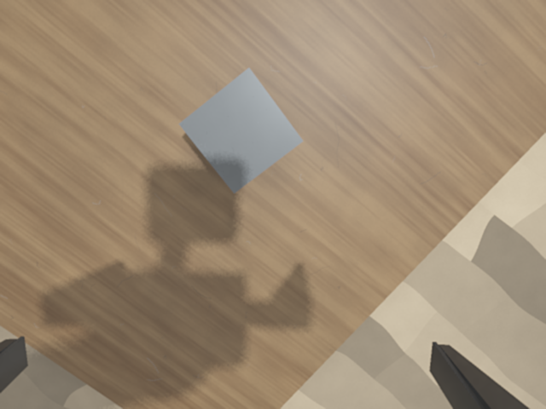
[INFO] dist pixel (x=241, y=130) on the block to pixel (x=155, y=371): 7 inches
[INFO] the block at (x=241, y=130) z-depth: 8 inches
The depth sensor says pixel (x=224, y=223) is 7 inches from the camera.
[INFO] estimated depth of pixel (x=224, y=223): 7 inches
